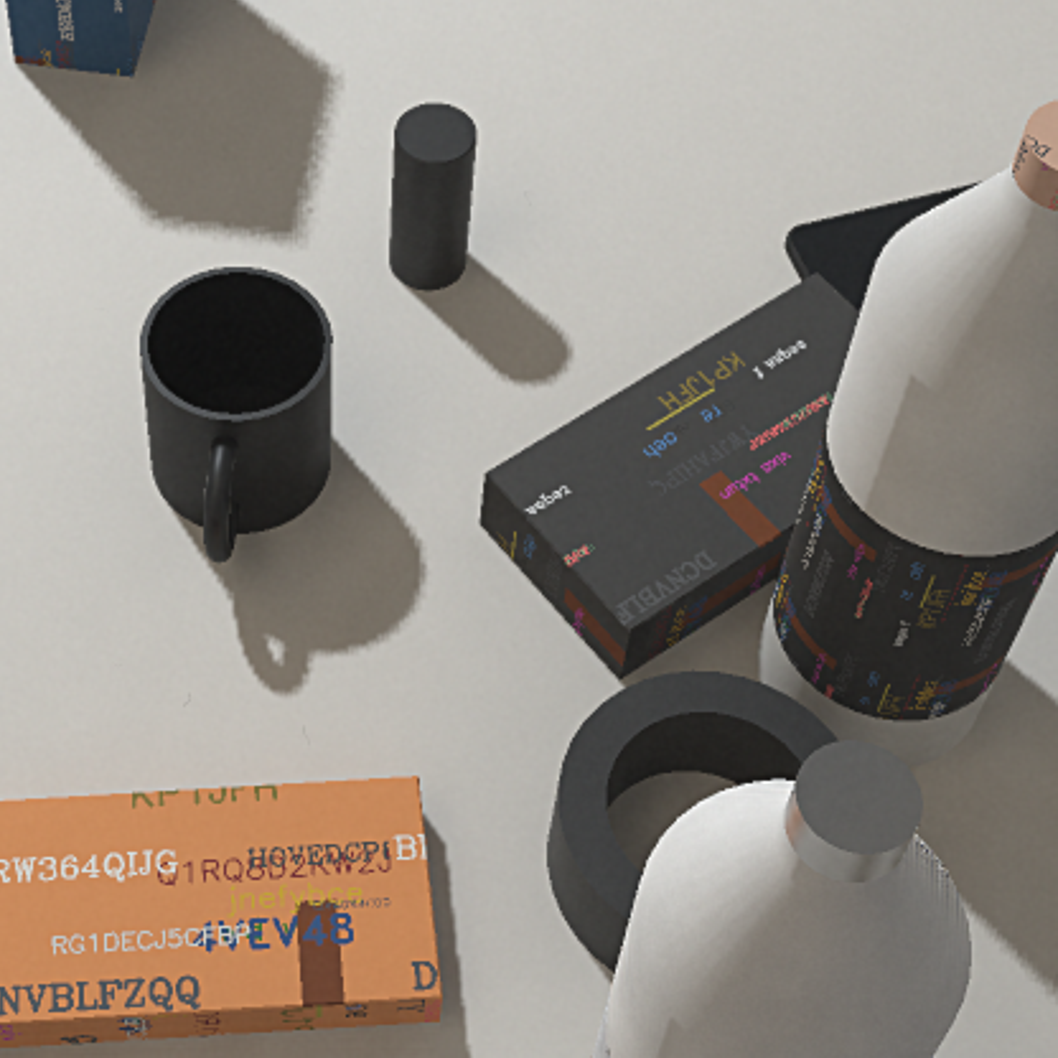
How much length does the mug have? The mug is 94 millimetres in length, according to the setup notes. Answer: 94 millimetres.
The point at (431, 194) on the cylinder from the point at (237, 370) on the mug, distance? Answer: 92 millimetres.
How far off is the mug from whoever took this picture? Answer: 845 millimetres.
